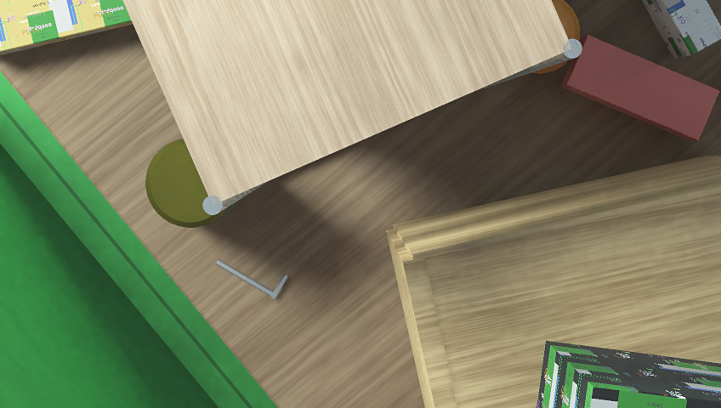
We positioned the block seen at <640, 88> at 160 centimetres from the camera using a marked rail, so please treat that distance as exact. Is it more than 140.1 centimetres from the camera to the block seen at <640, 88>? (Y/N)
Y
